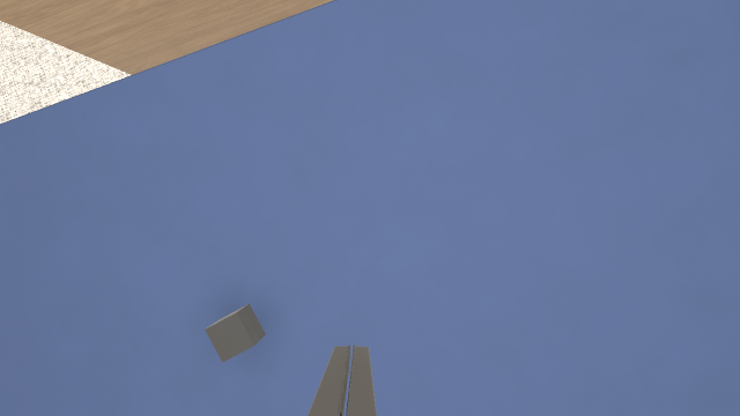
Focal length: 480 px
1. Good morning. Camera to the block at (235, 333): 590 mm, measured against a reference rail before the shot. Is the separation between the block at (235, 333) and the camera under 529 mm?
no
